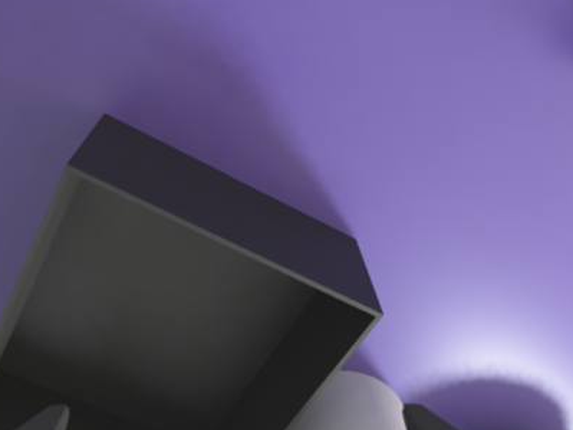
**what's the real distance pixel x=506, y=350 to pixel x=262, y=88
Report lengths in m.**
0.195 metres

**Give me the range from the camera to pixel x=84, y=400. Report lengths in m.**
0.312 metres

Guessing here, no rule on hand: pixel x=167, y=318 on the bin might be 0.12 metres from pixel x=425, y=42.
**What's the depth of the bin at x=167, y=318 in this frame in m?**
0.291 metres

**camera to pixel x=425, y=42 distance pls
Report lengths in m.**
0.241 metres

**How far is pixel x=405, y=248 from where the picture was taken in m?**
0.284 metres

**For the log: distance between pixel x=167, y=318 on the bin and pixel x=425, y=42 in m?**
0.18 metres

